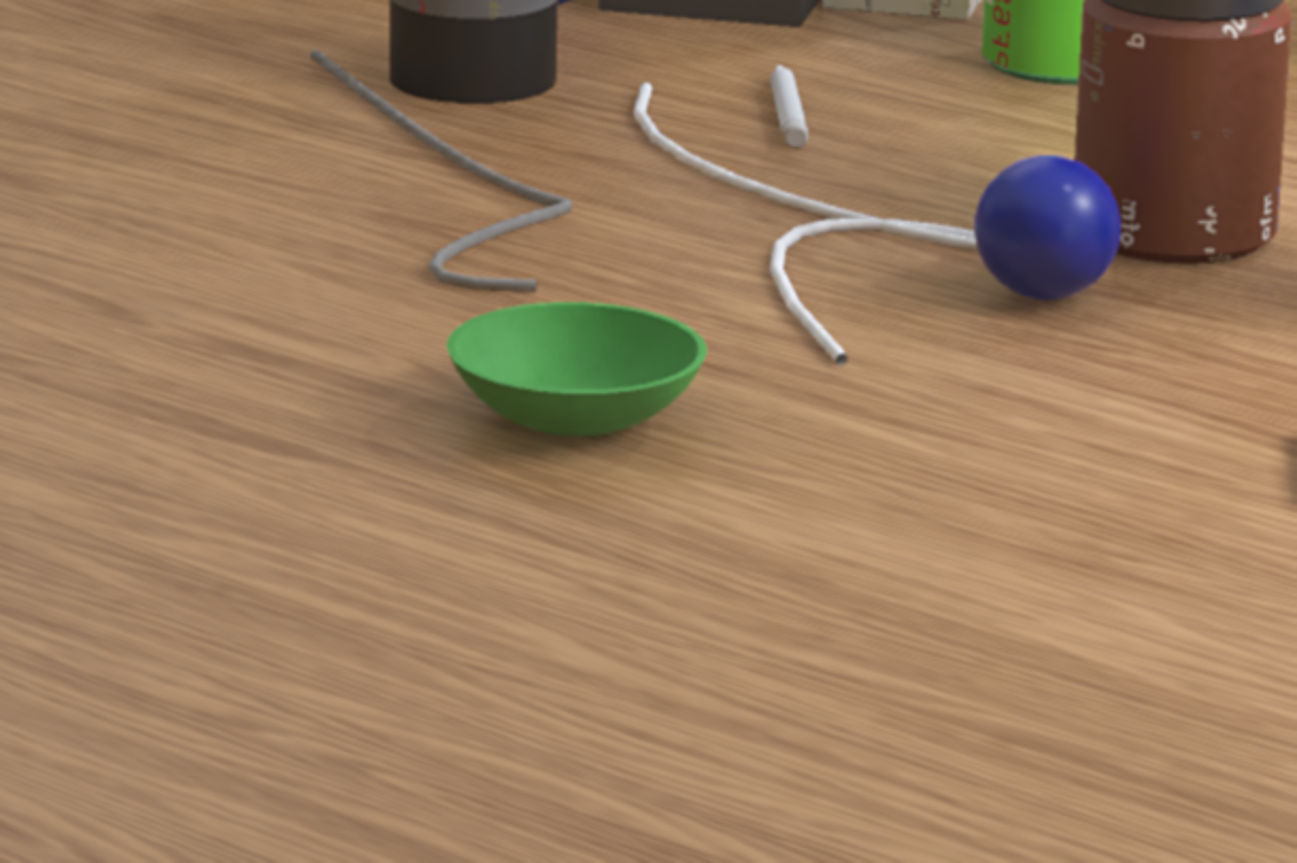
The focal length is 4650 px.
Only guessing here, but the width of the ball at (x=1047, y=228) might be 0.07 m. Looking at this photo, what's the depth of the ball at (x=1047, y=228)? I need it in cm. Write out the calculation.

True span ≈ 5.5 cm
Opposite edges: (974, 227), (1119, 227)
Span in pixels = 1119 − 974 = 145 px
Distance = focal length × true span / span in pixels = 4650 × 5.5 / 145 = 176.4 cm
